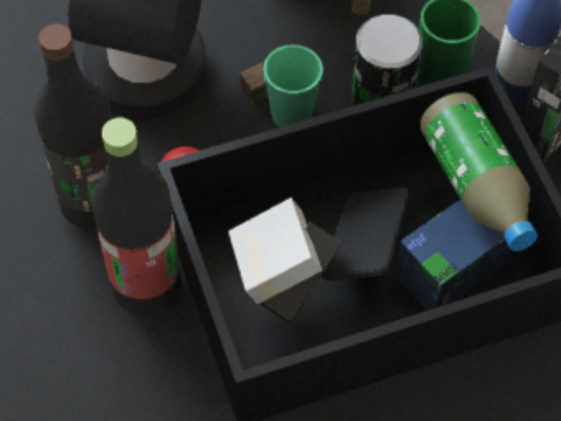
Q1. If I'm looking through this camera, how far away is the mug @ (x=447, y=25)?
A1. Close to 1.56m.

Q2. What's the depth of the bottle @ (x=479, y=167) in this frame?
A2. 1.36m, roughly.

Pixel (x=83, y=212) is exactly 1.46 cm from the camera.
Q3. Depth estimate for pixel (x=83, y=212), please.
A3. 1.46 cm can't be right. It looks like about 1.46m.

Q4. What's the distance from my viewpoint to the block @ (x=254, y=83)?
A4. It's 1.55m away.

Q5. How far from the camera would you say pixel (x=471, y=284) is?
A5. About 1.44m from the camera.

